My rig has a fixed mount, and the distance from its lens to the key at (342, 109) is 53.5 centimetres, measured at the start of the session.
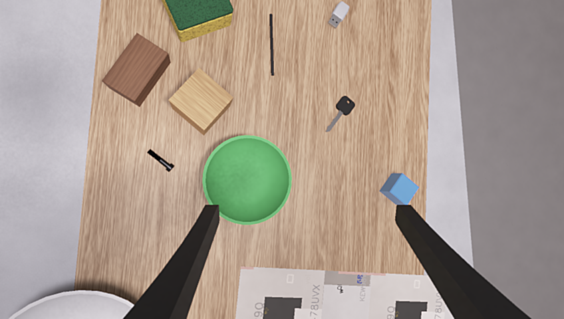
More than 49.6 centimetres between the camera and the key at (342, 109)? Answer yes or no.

Yes.

